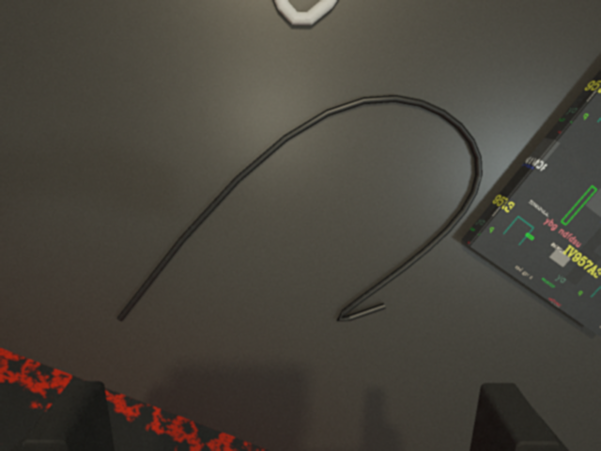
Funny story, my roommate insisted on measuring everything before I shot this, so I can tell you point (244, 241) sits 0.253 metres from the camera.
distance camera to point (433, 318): 0.279 metres
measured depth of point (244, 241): 0.253 metres
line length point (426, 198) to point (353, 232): 0.047 metres
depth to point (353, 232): 0.256 metres
